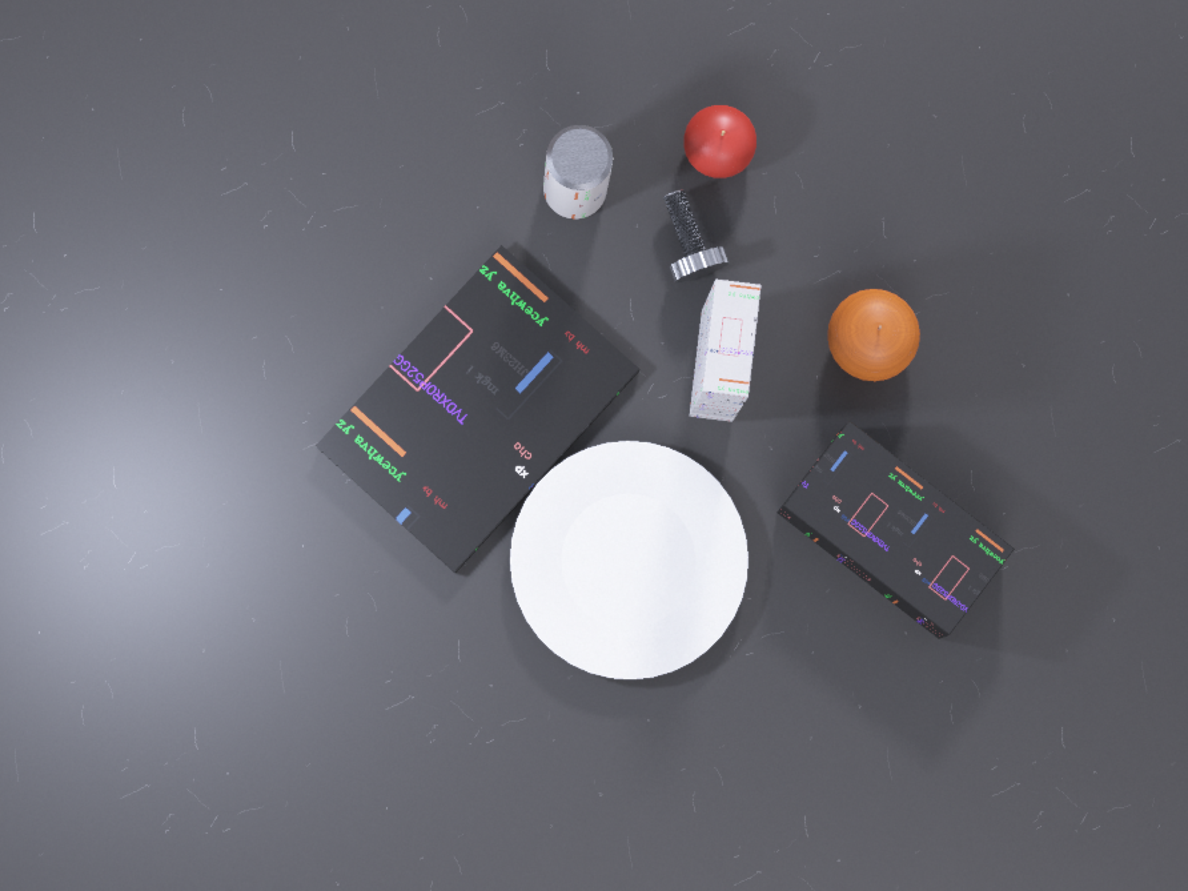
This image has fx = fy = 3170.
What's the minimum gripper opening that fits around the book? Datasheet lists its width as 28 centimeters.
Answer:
28 centimeters
